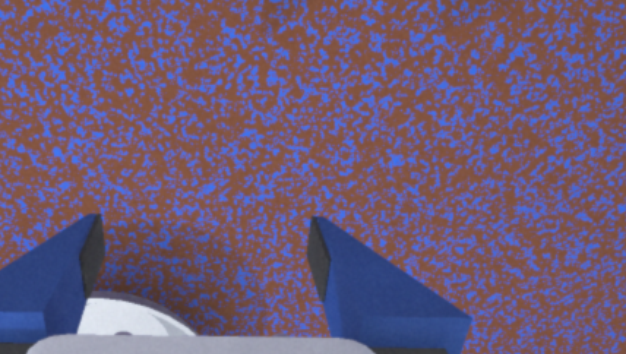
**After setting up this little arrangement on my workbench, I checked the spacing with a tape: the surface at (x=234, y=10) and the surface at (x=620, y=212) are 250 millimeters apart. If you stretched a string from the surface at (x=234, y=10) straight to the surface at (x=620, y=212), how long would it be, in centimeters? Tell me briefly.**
Measured in 3D, the distance from the surface at (x=234, y=10) to the surface at (x=620, y=212) is 25 cm.

